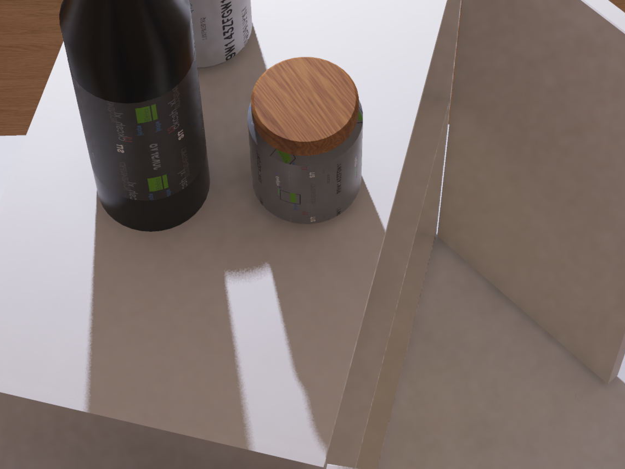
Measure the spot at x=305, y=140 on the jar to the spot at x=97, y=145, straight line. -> ~13 centimeters
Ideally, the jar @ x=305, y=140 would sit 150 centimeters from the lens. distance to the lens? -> ~105 centimeters
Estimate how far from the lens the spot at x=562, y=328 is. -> ~159 centimeters
